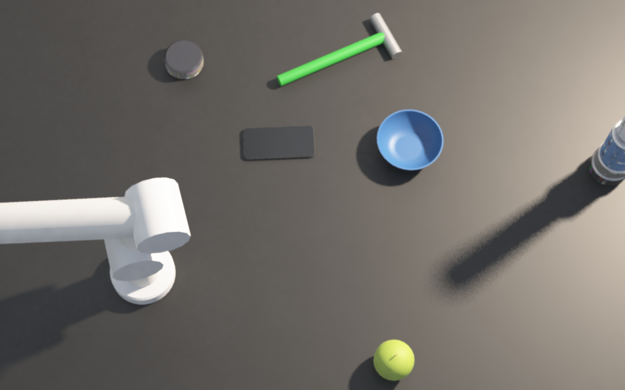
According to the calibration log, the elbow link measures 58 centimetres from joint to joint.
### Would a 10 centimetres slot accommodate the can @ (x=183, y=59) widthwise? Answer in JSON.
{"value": true}

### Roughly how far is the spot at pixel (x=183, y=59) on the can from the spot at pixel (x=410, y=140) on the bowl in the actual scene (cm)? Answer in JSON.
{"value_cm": 53}

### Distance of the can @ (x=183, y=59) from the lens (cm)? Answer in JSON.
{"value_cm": 258}

